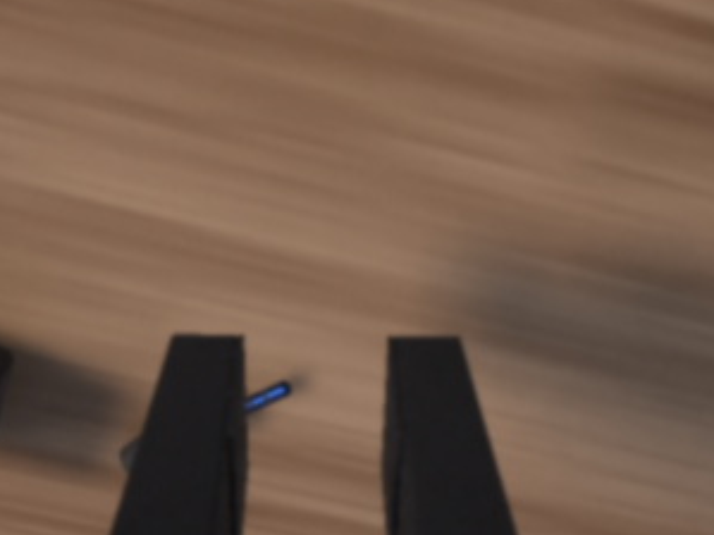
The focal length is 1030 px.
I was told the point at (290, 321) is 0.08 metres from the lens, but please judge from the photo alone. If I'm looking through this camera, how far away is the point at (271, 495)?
~0.229 metres.
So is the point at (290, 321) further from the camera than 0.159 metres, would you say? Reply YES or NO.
YES.
